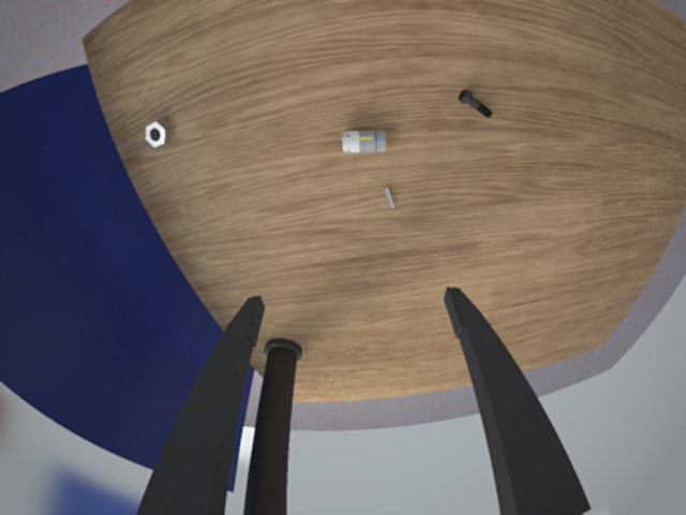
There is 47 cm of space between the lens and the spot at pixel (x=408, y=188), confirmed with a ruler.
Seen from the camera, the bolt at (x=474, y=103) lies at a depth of 34.9 cm.
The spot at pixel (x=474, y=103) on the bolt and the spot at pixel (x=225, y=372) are 45.1 cm apart.
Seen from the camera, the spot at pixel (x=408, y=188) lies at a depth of 47 cm.
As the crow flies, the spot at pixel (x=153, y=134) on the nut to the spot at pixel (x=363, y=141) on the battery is 36.9 cm.
